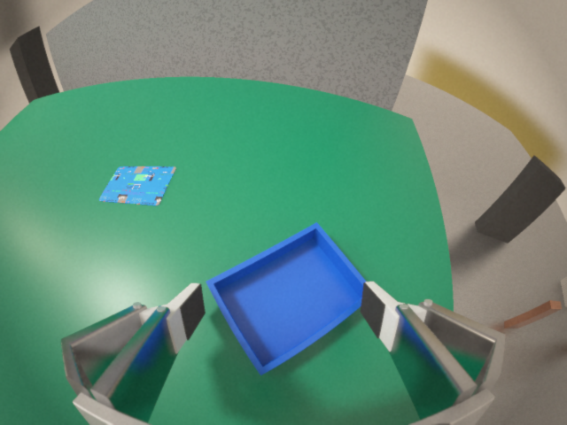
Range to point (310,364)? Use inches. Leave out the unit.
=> 4.9
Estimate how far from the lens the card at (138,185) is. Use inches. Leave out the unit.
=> 8
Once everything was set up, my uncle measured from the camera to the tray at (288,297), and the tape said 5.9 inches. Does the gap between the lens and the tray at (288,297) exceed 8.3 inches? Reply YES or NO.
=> NO.
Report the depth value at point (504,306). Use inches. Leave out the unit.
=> 31.7
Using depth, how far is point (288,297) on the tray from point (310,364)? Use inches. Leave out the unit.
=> 2
